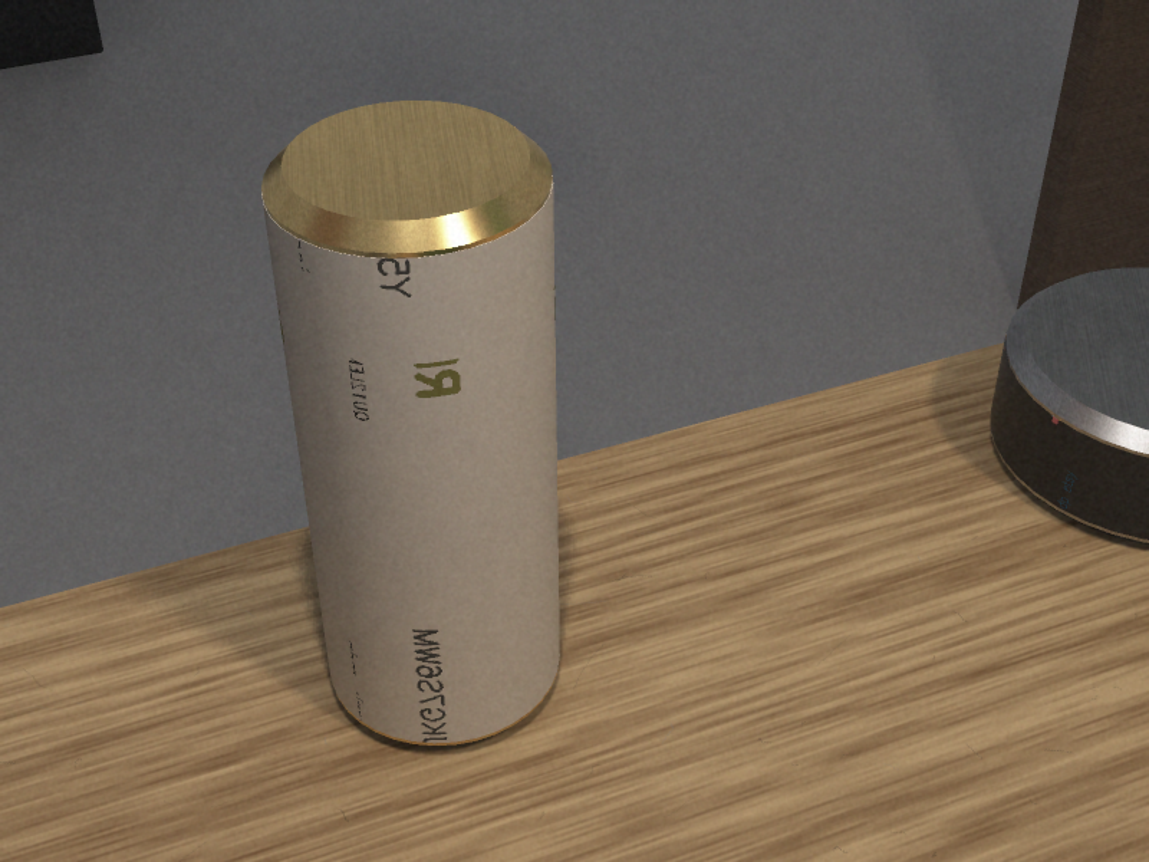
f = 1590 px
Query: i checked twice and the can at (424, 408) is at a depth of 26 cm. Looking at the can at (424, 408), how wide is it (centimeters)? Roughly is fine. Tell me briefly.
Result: 5 cm wide.
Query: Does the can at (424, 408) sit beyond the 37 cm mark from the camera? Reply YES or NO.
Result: NO
